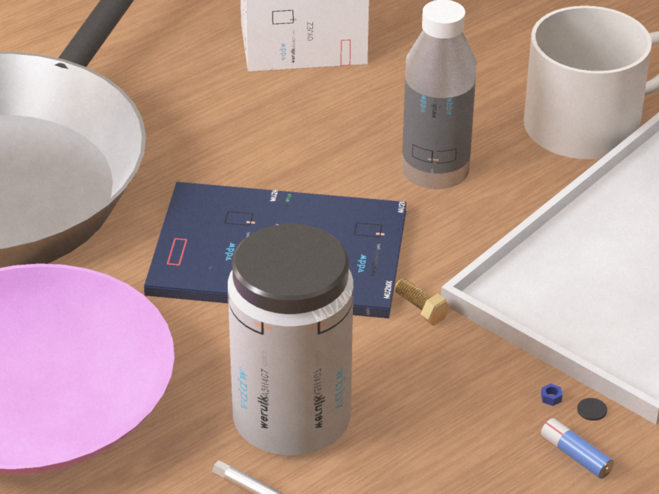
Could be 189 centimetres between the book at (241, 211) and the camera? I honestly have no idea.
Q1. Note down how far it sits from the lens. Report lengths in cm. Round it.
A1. I'd say 139 centimetres.

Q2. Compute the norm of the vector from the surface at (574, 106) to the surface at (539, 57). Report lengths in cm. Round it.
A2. roughly 5 centimetres

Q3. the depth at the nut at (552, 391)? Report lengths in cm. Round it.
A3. Its depth is about 126 centimetres.

